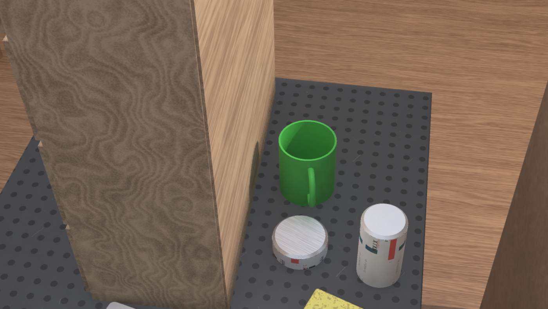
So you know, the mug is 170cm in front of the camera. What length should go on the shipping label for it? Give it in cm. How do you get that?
Distance = 170.0 cm, as given
Opposite edges: (307, 120), (307, 206)
Apparent span = 206 - 120 = 86 px
Focal length ≈ 770 px
True span = distance * apparent span / focal length = 170.0 * 86 / 770 = 19.0 cm
